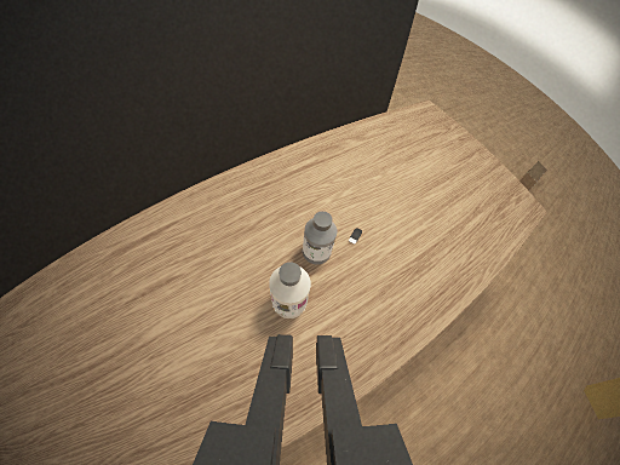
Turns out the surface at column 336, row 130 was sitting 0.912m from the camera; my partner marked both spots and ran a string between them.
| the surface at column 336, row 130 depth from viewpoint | 0.912m |
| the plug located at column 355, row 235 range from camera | 0.696m |
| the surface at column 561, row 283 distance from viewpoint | 1.602m |
